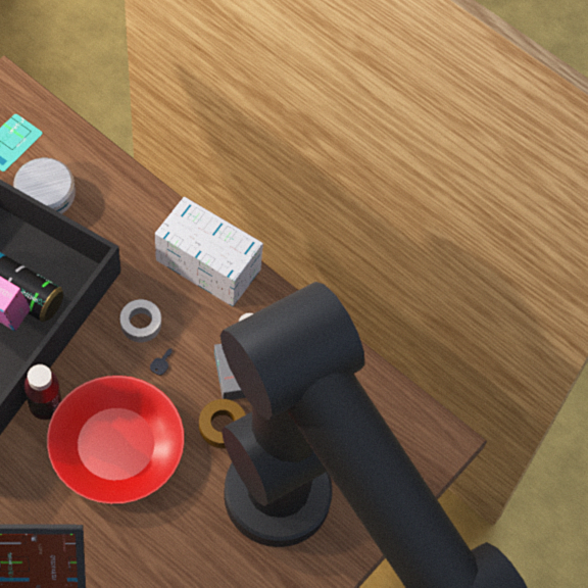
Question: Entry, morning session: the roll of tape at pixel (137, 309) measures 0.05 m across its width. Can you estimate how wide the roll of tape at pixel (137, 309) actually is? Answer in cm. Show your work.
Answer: Actual size = 5.0 cm (as stated)
No estimate is needed, so the answer is 5.0 cm.
